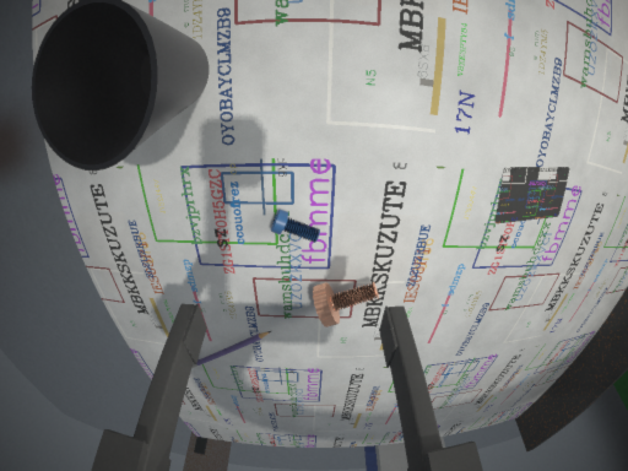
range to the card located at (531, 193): 21.2 centimetres
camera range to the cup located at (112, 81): 13.8 centimetres
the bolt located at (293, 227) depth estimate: 21.9 centimetres
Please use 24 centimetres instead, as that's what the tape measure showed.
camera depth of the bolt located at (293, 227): 24 centimetres
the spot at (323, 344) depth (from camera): 34.3 centimetres
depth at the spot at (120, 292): 30.6 centimetres
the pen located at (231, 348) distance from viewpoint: 34.2 centimetres
